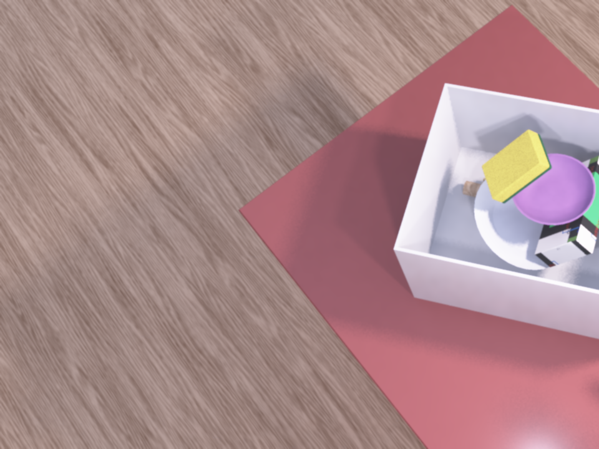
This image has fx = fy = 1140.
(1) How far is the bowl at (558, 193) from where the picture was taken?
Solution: 6.1 feet
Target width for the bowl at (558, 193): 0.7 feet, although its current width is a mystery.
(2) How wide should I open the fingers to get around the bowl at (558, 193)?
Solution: 0.4 feet
